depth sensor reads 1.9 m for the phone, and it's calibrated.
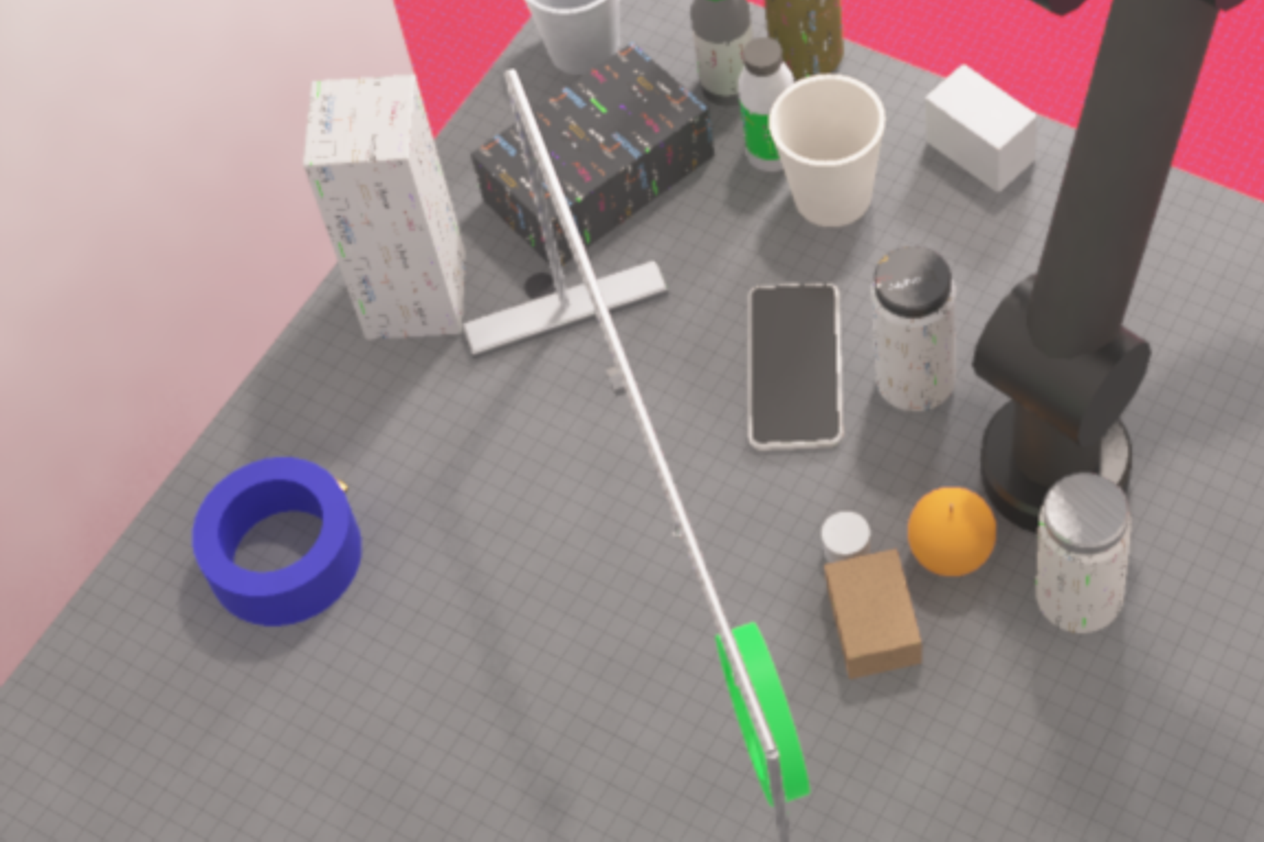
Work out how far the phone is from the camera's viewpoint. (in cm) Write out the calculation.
Distance = 190.0 cm (from the question)
No estimate is needed, so the answer is 190.0 cm.
